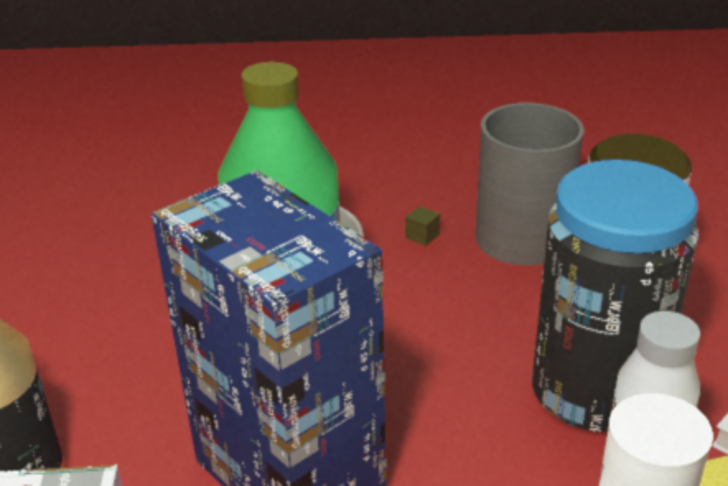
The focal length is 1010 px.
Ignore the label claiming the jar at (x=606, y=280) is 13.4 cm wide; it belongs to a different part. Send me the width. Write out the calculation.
Depth ≈ 57.6 cm
Endpoints: (541, 280), (680, 310)
Size in pixels = sqrt((680 - 541)^2 + (310 - 280)^2) = 142 px
Actual size = depth * size in pixels / focal length = 57.6 * 142 / 1010 = 8.1 cm
